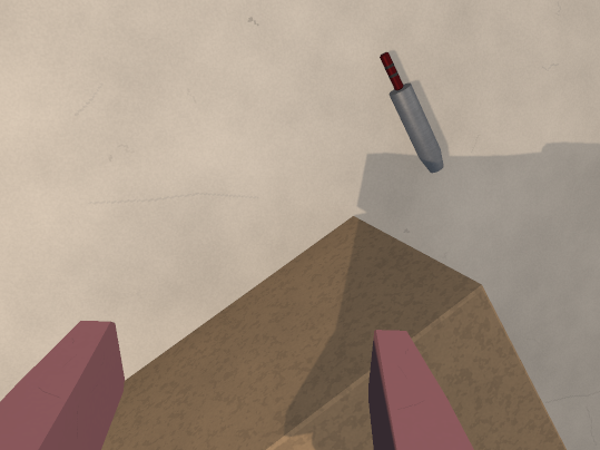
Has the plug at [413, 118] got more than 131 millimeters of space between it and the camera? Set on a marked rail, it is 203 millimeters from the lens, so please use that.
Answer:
Yep
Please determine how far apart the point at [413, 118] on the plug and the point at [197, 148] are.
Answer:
78 millimeters
